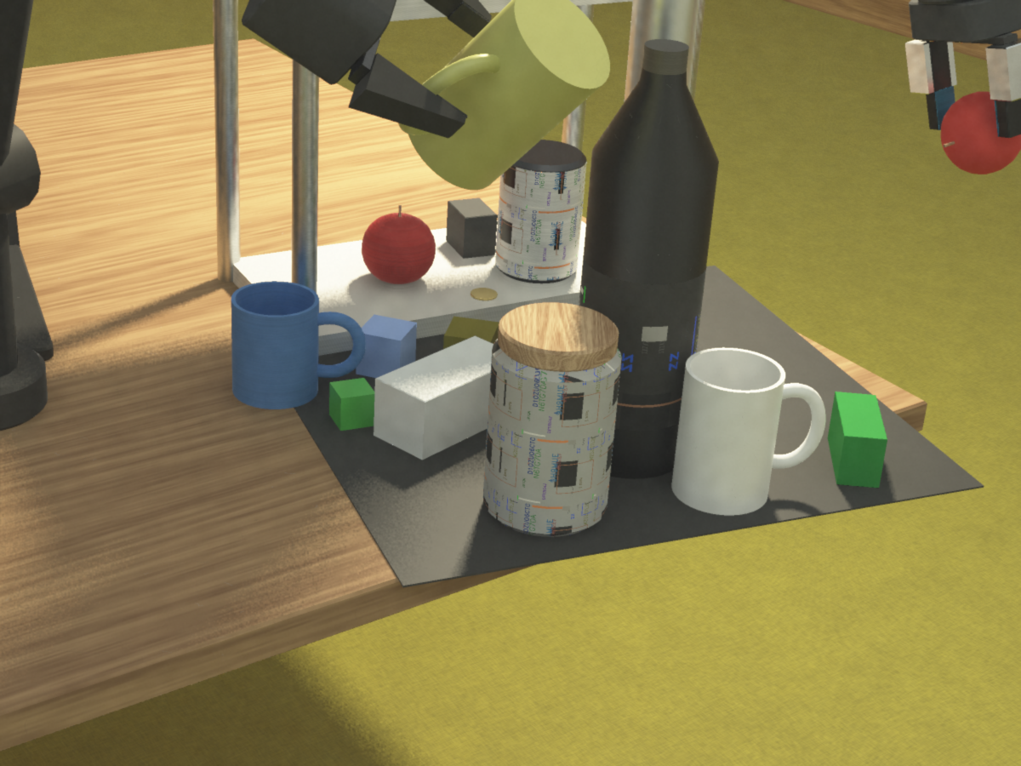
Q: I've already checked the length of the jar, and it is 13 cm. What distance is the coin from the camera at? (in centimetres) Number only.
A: 123.1
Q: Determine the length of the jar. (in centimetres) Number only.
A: 13
